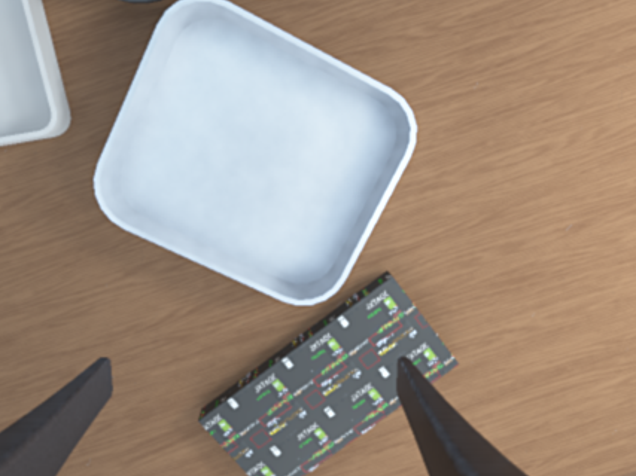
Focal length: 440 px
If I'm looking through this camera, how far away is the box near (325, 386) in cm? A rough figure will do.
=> Around 47 cm.
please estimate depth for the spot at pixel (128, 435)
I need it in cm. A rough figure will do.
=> 49 cm from the camera.
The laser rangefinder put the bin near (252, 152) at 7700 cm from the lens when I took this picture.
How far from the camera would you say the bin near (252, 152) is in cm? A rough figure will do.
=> I think there's been a mix-up: it looks like 43 cm, not 7700 cm.
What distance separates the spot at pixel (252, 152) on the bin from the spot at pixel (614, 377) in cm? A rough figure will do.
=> Straight line: 48 cm.
